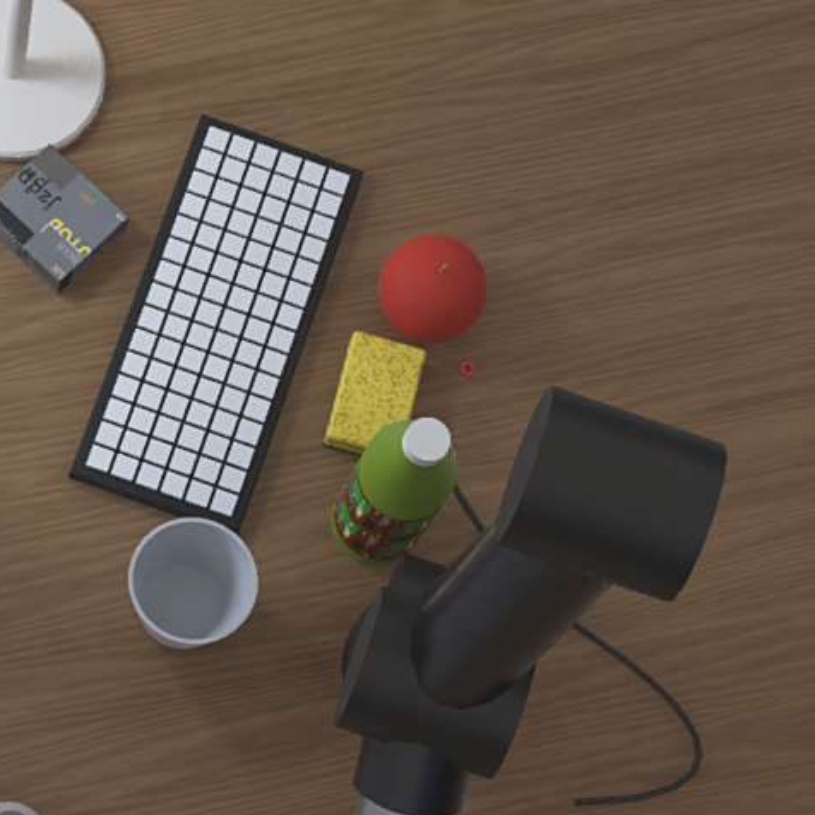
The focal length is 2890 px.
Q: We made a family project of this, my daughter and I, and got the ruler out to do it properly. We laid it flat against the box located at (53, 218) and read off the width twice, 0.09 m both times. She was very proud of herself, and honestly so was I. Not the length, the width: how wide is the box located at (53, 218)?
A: 0.09 m
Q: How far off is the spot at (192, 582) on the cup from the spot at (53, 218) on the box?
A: Around 0.3 m
